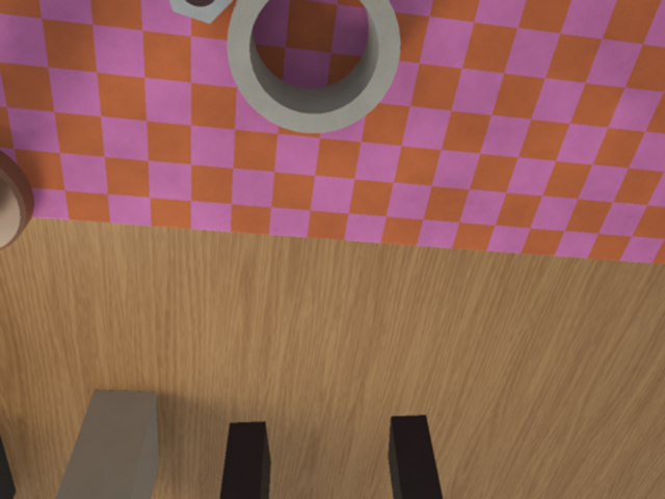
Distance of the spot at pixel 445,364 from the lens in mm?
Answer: 1712 mm
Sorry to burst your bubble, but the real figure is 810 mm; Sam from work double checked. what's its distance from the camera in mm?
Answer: 810 mm
